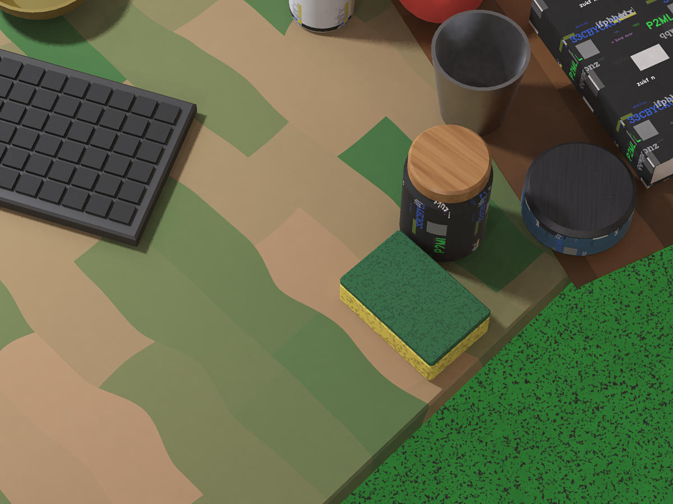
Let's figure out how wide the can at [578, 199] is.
0.08 m or so.

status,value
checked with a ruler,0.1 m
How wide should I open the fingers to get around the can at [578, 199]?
0.1 m

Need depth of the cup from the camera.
Depth: 1.75 m.

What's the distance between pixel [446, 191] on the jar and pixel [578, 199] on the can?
It comes to 0.15 m.

